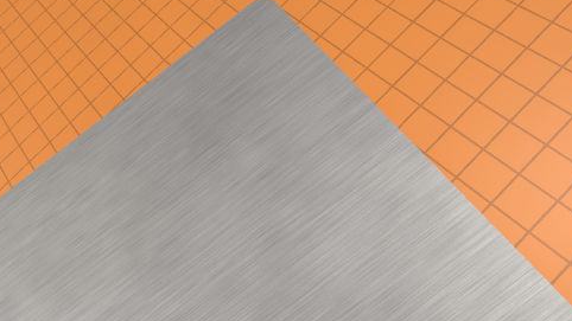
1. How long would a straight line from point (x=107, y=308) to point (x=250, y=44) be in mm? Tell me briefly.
Approximately 152 mm.
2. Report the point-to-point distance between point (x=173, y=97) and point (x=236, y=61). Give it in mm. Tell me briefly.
40 mm
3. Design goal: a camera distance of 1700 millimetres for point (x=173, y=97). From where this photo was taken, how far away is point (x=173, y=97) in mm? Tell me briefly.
233 mm, roughly.
